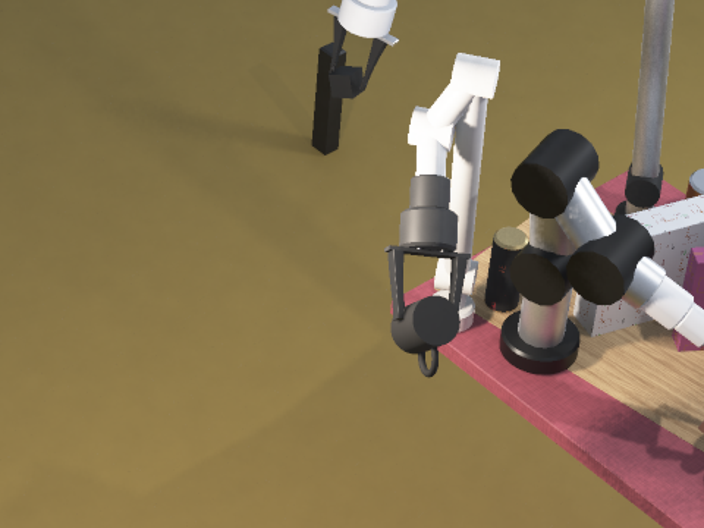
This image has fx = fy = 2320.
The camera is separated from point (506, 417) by 4.3 meters.
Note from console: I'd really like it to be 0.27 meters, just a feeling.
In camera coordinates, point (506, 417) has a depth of 4.3 meters.
